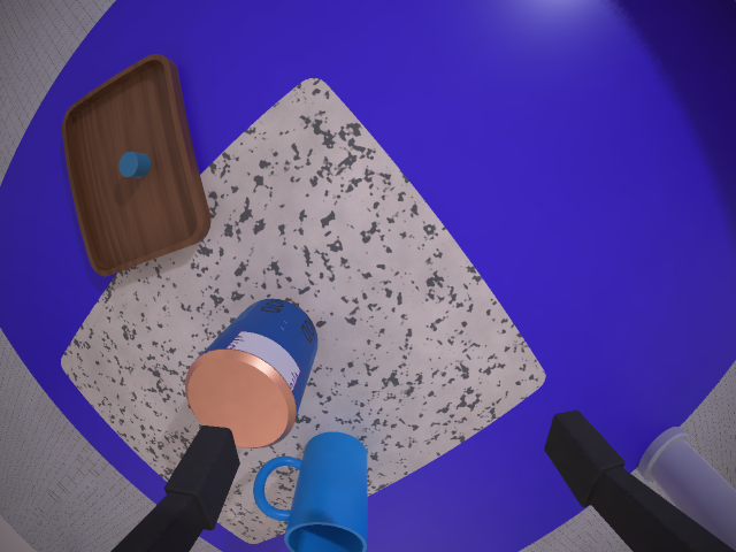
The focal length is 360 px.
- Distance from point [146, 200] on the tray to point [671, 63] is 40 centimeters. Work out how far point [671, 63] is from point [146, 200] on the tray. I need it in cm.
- 40 centimeters
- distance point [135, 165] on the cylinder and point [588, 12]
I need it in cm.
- 31.9 centimeters
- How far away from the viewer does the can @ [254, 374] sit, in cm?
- 13.7 centimeters
